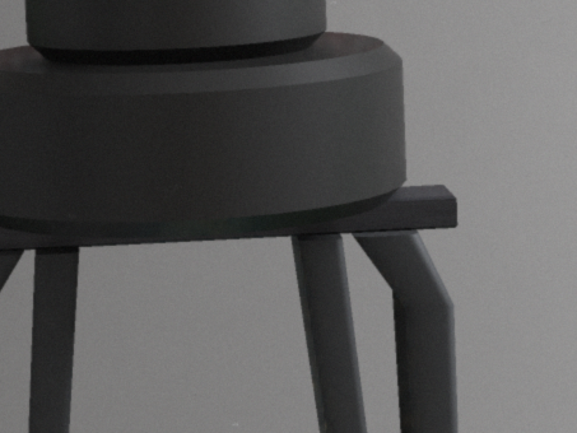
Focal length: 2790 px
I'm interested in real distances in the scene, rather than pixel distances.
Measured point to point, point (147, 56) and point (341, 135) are 1.4 inches apart.
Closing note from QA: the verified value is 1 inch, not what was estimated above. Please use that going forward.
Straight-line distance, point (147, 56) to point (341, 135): 1 inch.
